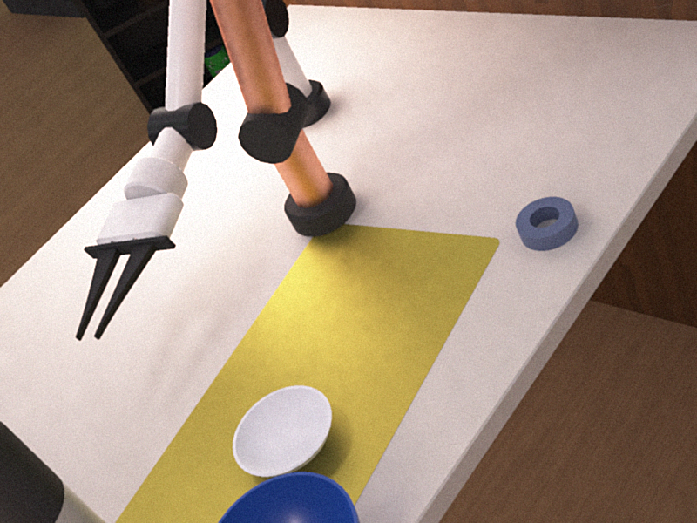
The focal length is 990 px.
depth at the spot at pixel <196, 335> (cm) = 116.6
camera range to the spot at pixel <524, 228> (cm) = 104.1
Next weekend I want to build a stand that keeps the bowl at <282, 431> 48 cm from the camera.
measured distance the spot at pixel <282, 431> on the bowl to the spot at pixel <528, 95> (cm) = 53.6
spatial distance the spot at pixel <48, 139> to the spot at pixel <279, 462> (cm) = 248.8
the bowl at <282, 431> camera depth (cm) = 99.4
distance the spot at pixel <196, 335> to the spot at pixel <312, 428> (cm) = 24.6
